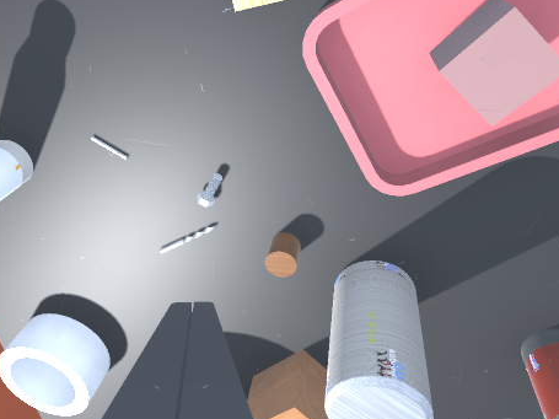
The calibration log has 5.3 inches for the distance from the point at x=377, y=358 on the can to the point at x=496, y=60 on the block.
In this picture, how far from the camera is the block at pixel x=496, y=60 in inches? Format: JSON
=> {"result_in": 7.1}
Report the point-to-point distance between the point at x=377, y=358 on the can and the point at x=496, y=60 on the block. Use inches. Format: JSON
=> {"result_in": 5.3}
